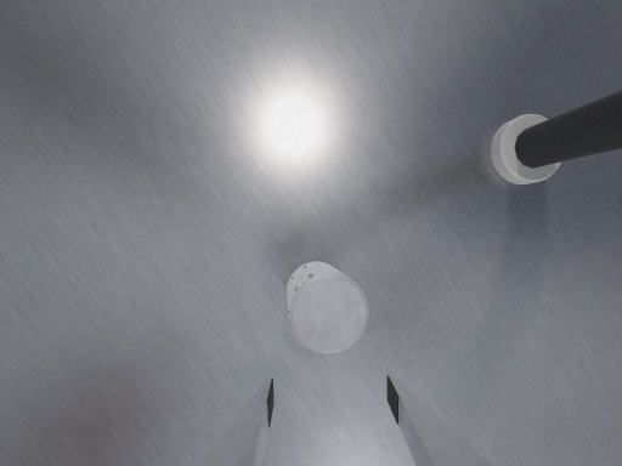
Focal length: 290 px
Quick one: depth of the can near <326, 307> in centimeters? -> 26.5 cm.
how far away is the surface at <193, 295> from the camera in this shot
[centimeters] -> 36 cm.
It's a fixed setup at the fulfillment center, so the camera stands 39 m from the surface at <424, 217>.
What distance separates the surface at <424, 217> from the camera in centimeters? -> About 38.9 cm, going by the photo. Is 39 m a typo?
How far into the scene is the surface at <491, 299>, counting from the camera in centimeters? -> 40 cm.
